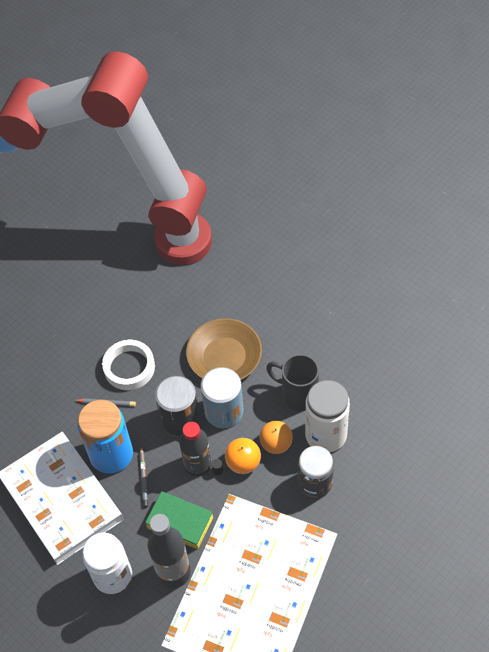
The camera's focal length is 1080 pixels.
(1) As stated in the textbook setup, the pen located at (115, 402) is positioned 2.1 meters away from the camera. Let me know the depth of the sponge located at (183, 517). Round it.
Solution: That's 1.9 meters.
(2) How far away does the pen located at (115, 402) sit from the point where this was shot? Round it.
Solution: 2.1 meters from the camera.
